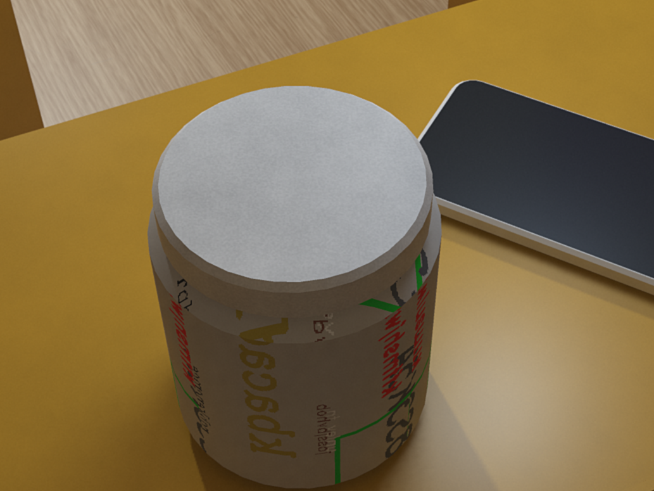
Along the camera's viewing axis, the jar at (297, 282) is 31.6 centimetres out.
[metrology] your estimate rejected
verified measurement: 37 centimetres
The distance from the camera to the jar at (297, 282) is 37 centimetres.
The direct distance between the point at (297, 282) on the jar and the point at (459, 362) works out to 14.9 centimetres.
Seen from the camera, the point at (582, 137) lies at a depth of 57 centimetres.
